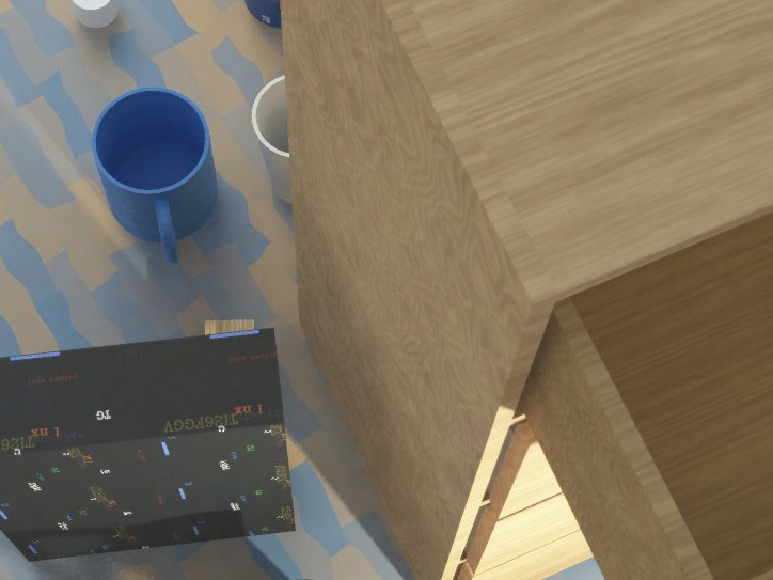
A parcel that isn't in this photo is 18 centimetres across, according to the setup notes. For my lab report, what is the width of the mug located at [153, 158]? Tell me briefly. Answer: Looks like 8 centimetres.
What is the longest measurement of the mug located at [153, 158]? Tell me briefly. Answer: Roughly 13 centimetres.
